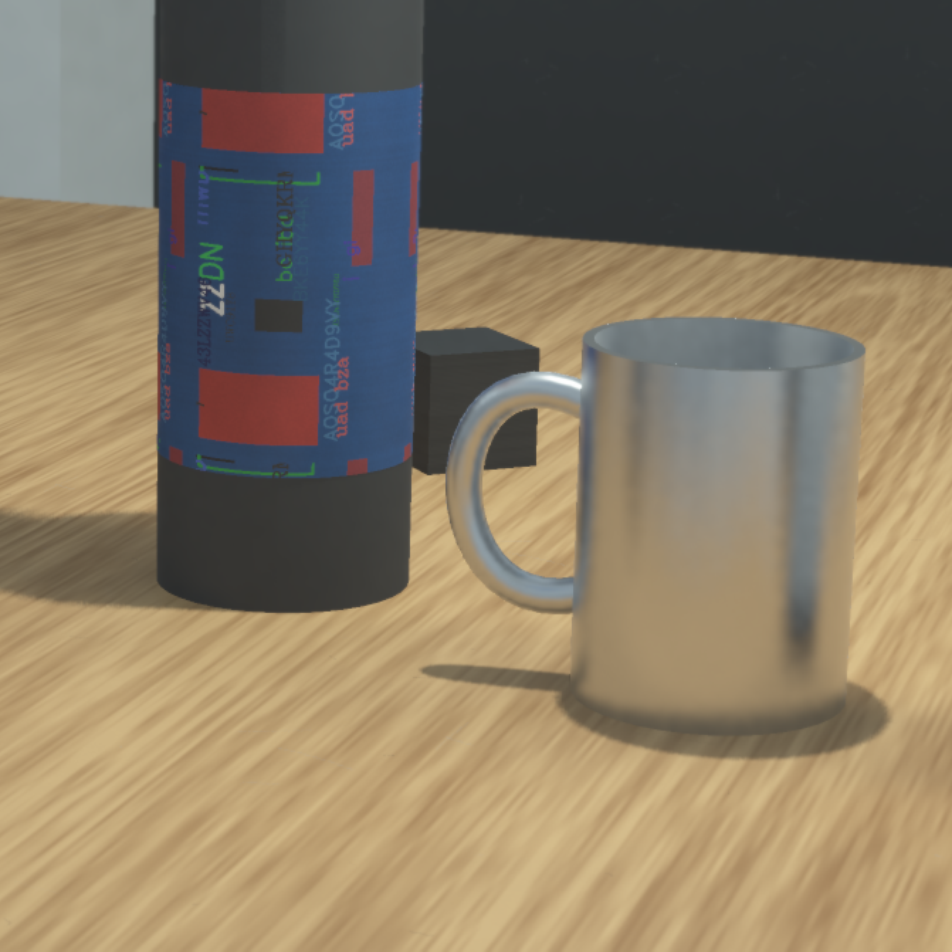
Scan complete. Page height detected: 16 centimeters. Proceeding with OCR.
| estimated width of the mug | 10.9 centimeters |
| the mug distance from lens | 73.9 centimeters |
